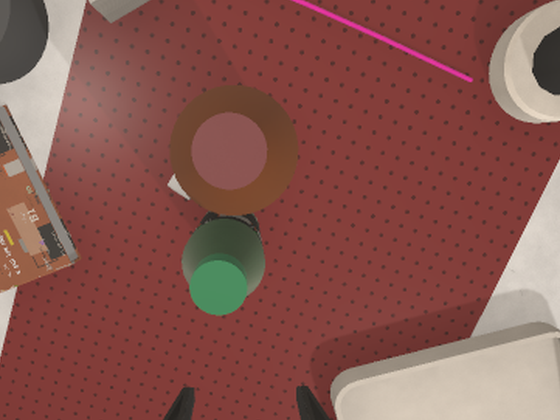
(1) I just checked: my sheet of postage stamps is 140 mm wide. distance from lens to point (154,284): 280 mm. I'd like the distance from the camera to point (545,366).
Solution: Depth: 322 mm.
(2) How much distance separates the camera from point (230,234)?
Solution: Depth: 185 mm.
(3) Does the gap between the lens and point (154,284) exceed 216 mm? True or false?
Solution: true
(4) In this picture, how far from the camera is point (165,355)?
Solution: 291 mm from the camera.
